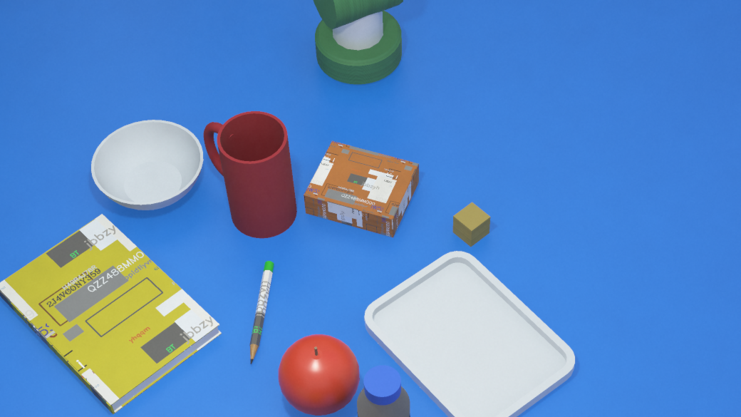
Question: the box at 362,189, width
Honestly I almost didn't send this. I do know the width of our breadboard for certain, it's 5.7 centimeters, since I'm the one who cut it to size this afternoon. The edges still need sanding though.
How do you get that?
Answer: Distance from the camera ~ 127.2 cm
Edge pixels: (314, 175), (409, 201)
Apparent size = sqrt((409 - 314)**2 + (201 - 175)**2) = 98 px
Focal length ~ 1300 px
Real size = distance from the camera * apparent size / focal length = 127.2 * 98 / 1300 = 9.6 cm
